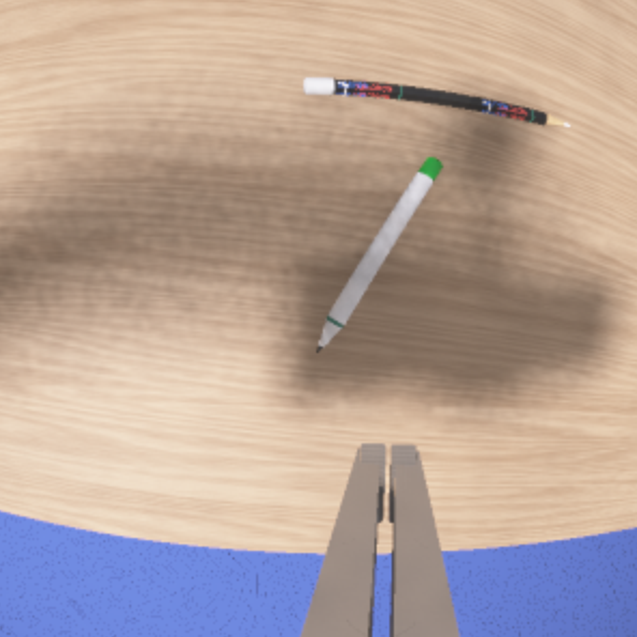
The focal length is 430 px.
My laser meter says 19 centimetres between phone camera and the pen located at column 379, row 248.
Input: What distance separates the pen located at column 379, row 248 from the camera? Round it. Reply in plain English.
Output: The answer is 19 centimetres.
